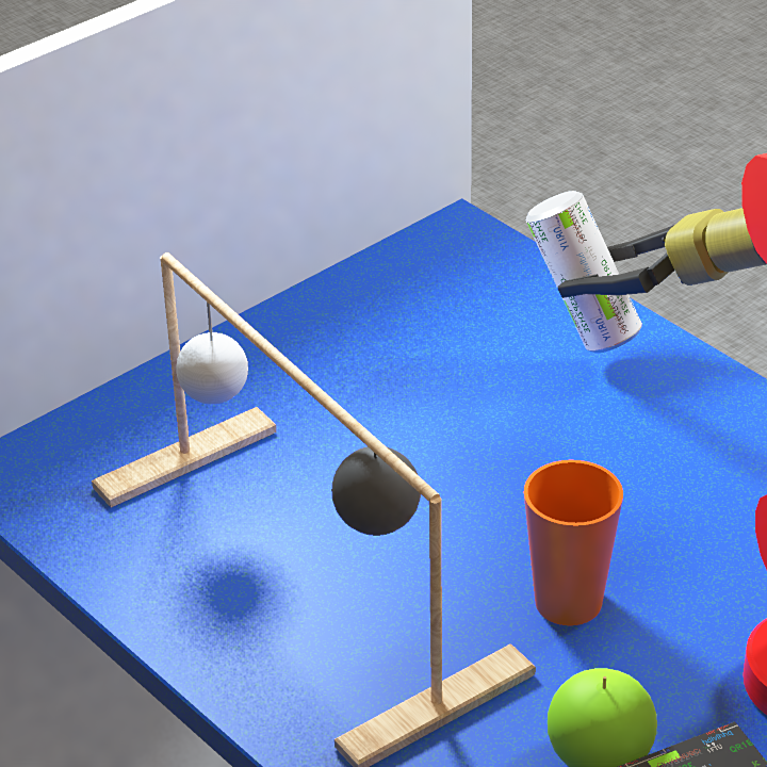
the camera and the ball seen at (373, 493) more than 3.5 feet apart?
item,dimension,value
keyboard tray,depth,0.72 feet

Yep

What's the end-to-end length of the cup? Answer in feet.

About 0.4 feet

